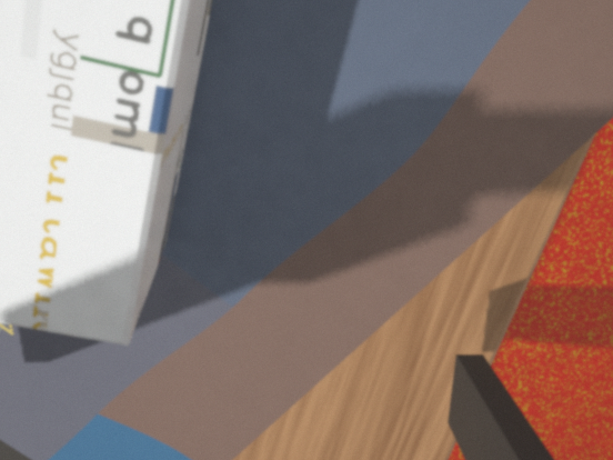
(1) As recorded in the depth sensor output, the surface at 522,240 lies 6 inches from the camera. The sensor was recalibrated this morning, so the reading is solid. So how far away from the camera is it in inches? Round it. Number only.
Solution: 6
